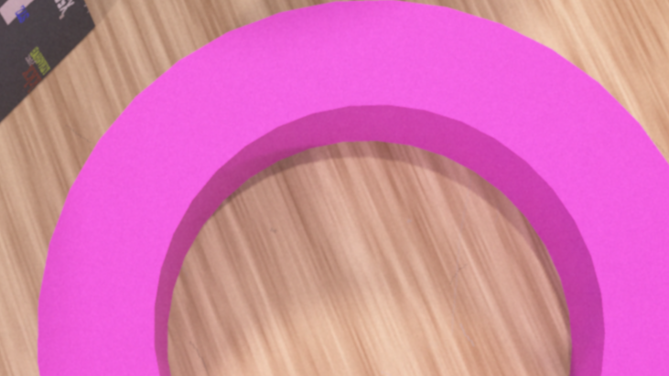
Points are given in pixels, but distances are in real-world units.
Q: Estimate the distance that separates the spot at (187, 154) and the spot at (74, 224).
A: approximately 0.9 in
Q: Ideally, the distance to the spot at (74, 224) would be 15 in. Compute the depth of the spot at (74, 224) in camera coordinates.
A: approximately 8 in
